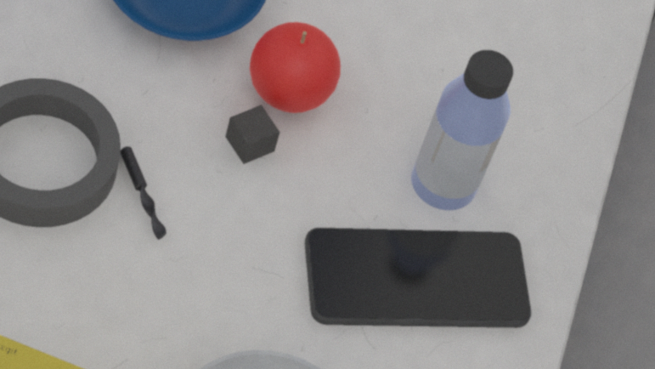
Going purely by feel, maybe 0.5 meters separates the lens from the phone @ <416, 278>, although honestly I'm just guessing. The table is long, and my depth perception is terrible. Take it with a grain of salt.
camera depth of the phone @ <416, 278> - 1.3 meters
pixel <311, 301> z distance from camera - 1.3 meters
